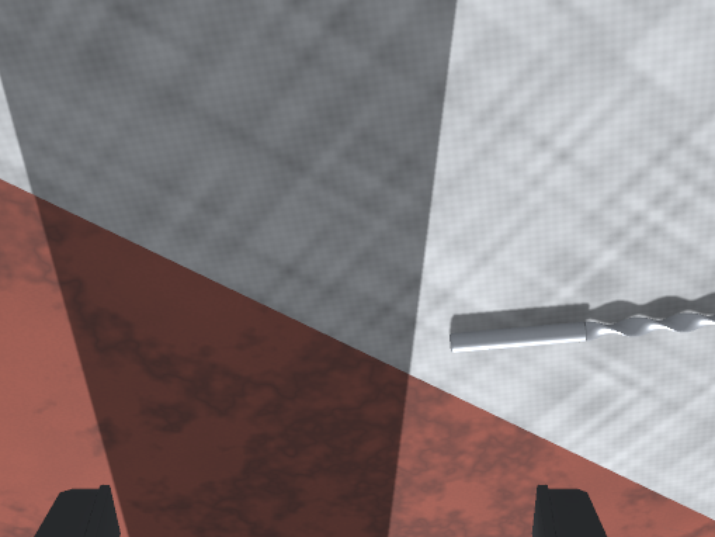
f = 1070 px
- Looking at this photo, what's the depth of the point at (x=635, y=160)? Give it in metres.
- 0.217 m
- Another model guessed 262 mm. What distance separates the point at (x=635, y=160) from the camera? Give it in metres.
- 0.217 m
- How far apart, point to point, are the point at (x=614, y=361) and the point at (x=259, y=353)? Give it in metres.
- 0.086 m
